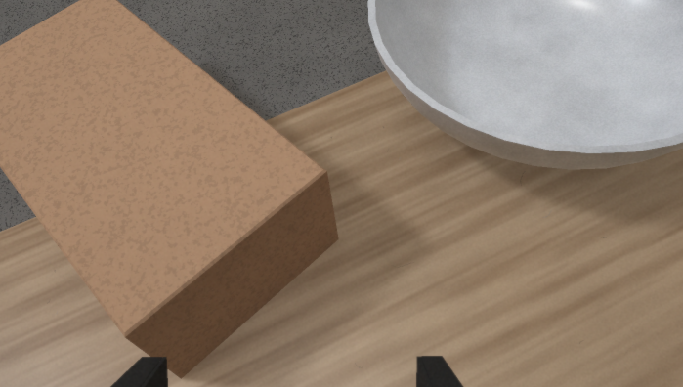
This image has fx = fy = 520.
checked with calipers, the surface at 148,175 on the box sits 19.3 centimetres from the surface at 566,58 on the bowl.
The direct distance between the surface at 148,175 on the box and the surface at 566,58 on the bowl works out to 19.3 centimetres.
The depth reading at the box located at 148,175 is 17.1 centimetres.
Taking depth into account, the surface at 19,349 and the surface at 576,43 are 27.2 centimetres apart.
